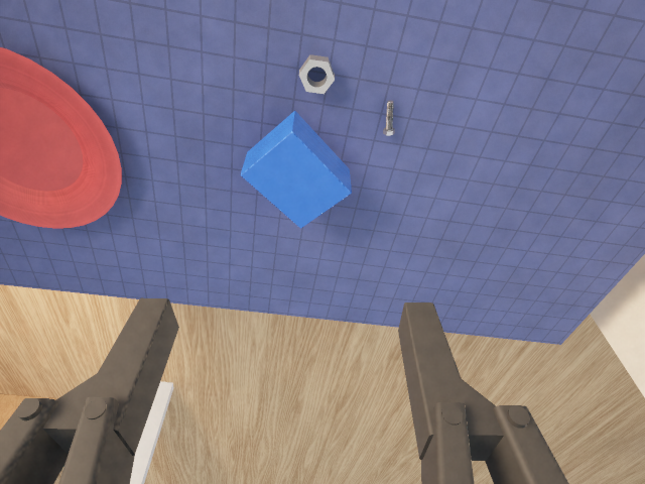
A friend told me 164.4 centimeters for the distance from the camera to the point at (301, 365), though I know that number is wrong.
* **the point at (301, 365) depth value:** 171 centimeters
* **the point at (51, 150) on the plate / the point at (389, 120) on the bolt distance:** 31.8 centimeters
